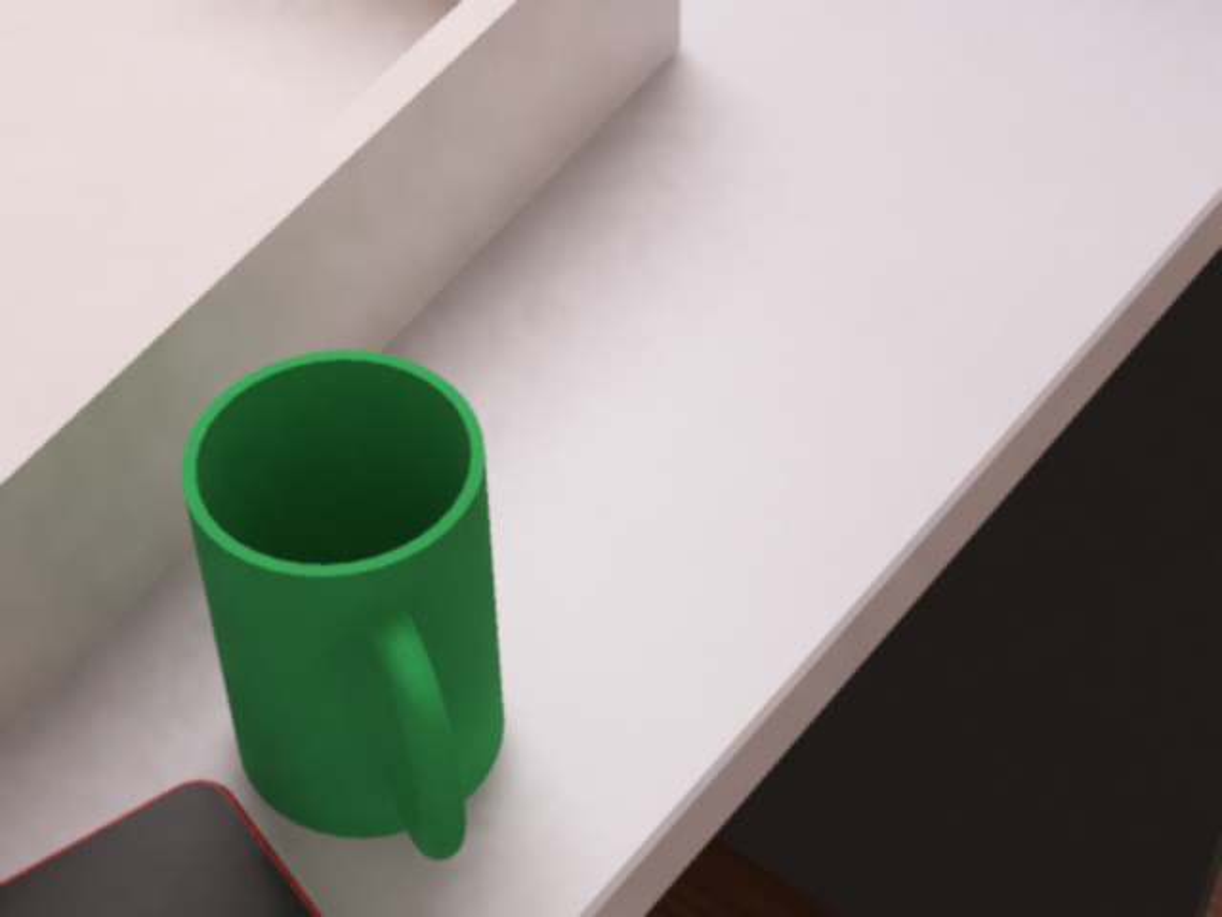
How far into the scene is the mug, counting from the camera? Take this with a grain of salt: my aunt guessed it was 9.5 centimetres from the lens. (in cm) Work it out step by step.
Real size: about 6.4 cm
Edge pixels: (211, 618), (495, 597)
Size in the image = sqrt((495 - 211)^2 + (618 - 597)^2) = 285 px
Focal length: about 2500 px
Distance = focal length * real size / size in the image = 2500 * 6.4 / 285 = 56.1 cm
